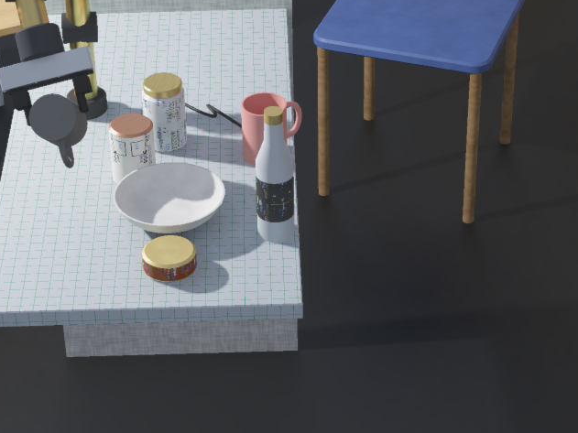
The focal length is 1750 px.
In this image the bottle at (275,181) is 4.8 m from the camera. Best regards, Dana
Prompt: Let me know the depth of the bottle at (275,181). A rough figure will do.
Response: 4.8 m.

